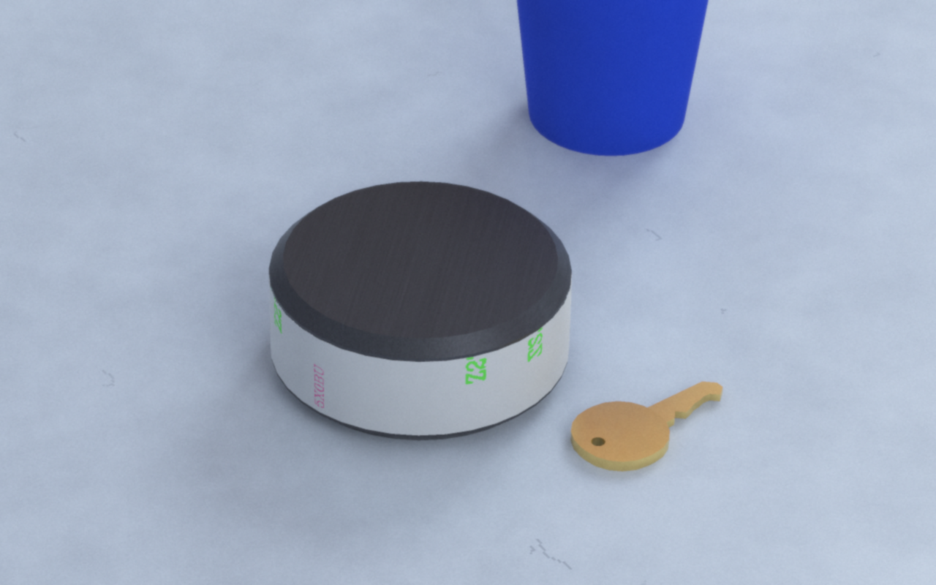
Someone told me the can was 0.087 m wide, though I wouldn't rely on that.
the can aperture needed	0.083 m.
